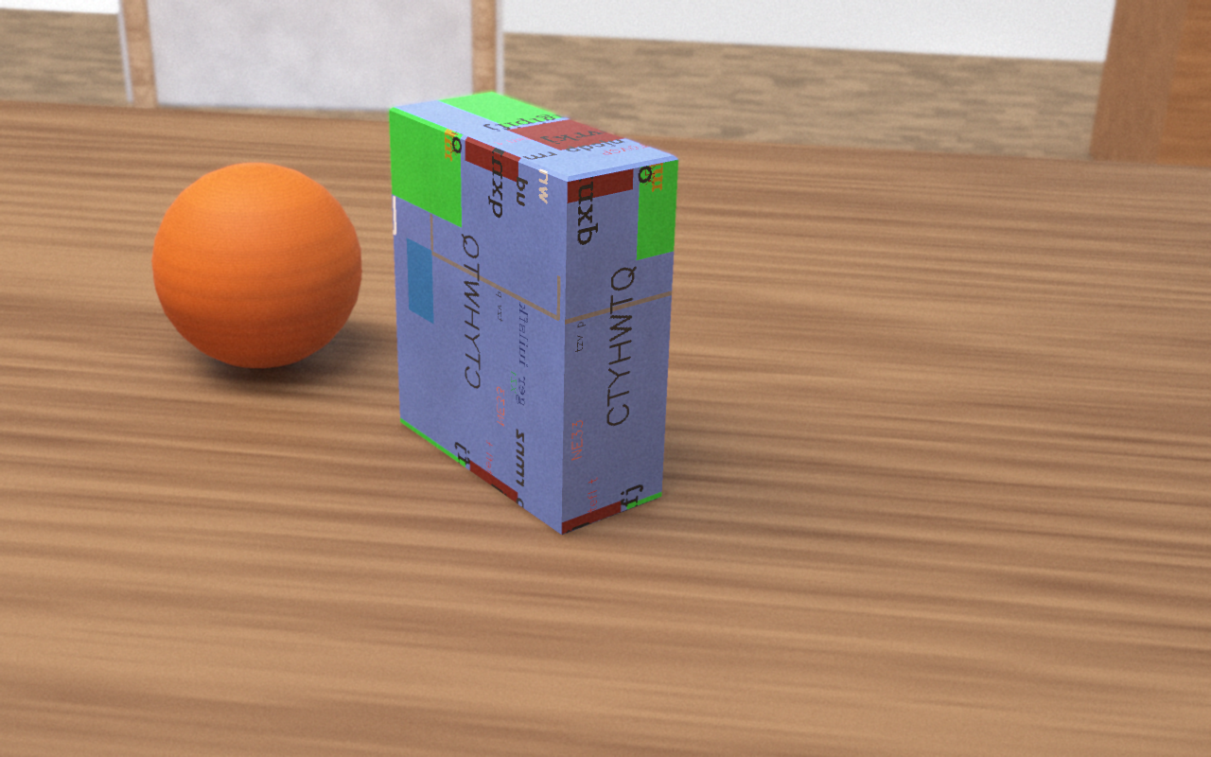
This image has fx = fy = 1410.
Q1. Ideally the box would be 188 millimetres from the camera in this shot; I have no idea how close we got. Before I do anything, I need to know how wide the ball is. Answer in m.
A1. 0.055

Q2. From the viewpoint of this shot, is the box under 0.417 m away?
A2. Yes.

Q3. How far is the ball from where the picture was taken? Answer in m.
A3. 0.364

